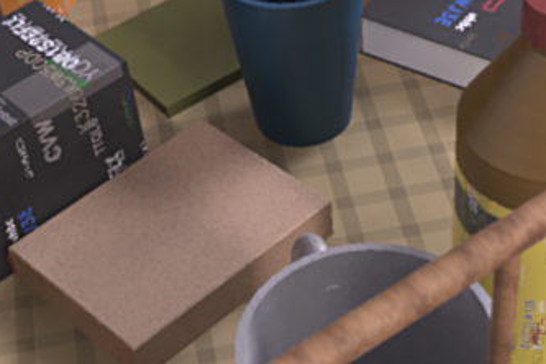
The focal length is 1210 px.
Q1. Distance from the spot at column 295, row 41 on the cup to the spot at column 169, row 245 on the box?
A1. 10.2cm

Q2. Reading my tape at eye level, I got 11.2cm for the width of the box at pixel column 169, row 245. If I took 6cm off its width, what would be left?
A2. 5.2cm

